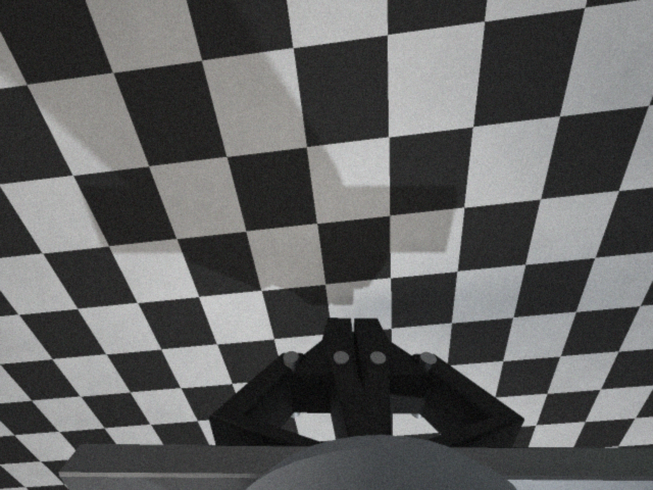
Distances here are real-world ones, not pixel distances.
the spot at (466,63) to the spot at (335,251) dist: 7.5 cm
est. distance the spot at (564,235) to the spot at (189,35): 15 cm
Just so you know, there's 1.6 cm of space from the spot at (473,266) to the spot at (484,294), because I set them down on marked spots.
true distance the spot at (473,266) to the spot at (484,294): 1.6 cm
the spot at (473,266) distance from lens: 11.1 cm
